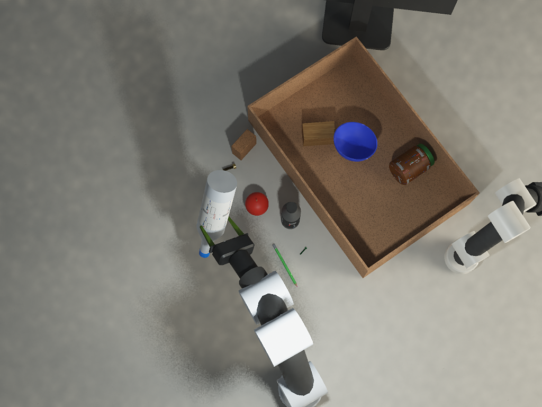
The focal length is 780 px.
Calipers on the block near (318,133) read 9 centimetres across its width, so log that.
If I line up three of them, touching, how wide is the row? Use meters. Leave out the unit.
0.27
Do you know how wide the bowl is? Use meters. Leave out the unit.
0.17
